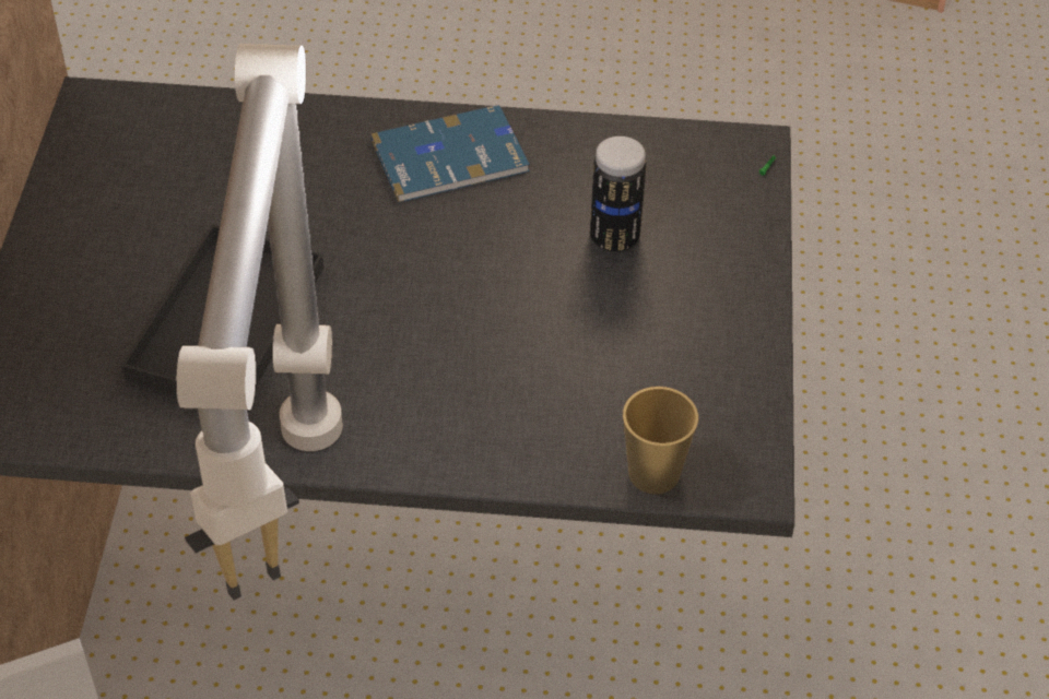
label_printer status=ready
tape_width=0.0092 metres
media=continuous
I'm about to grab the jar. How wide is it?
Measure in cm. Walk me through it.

Depth: about 233.5 cm
Opposite edges: (593, 192), (643, 195)
Apparent size = sqrt((643 - 593)^2 + (195 - 192)^2) = 50 px
Focal length: about 1870 px
Real size = depth * apparent size / focal length = 233.5 * 50 / 1870 = 6.2 cm
